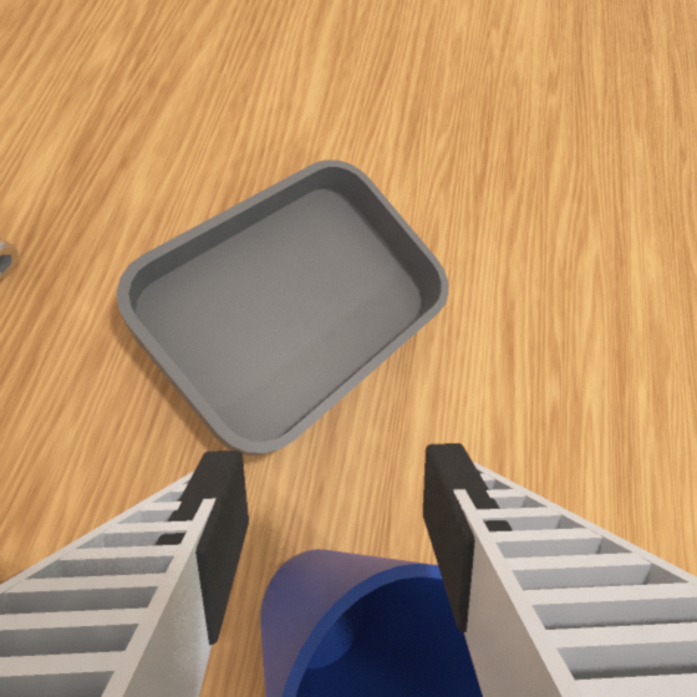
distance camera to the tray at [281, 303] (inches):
8.6
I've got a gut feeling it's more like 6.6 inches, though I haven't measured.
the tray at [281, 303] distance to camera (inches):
8.6
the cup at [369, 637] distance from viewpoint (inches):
7
